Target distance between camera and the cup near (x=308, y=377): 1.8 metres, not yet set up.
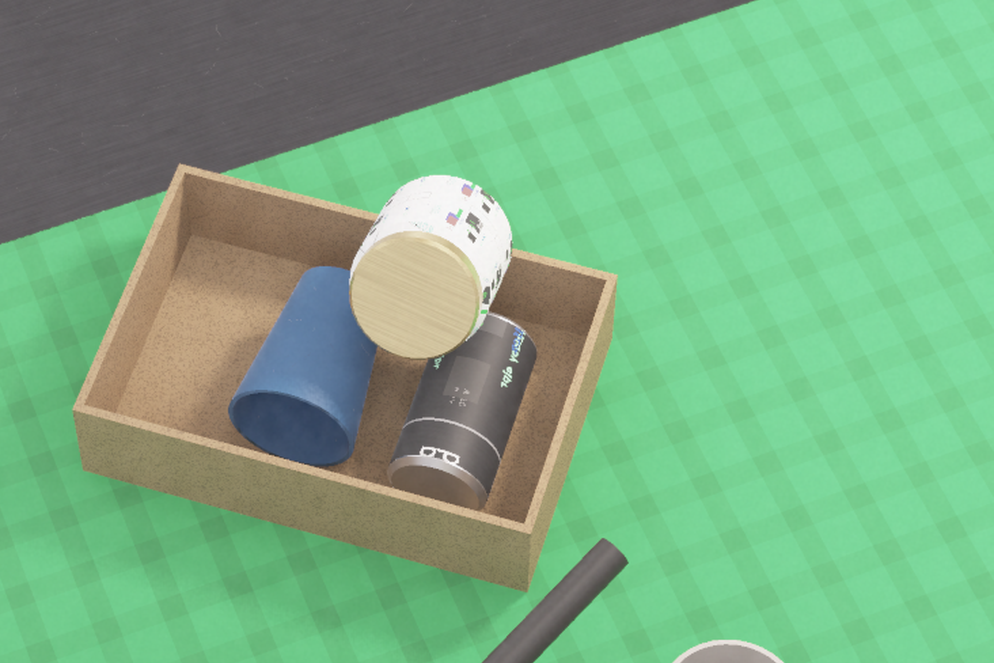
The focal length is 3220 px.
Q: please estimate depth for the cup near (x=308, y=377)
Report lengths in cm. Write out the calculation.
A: Physical size ≈ 7.3 cm
Opposite edges: (259, 350), (370, 378)
Size in pixels = √((370 − 259)² + (378 − 350)²) = 114 px
Depth = focal length × physical size / size in pixels = 3220 × 7.3 / 114 = 206.2 cm
